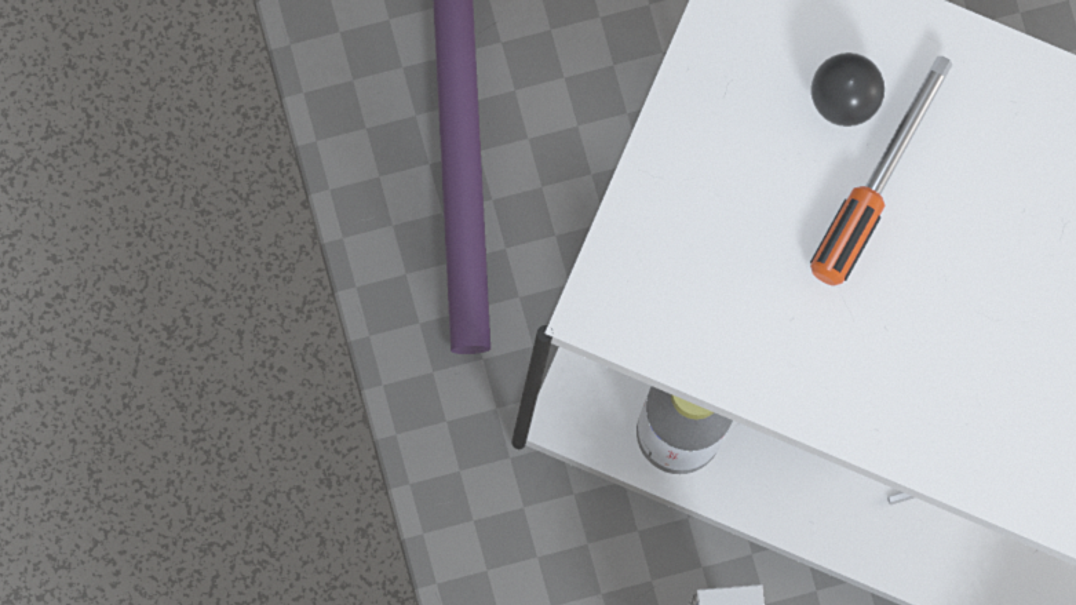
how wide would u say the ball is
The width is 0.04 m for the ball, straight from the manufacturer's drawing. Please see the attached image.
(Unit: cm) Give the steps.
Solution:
True span ≈ 4.0 cm (from the question)
No estimate is needed, so the answer is 4.0 cm.
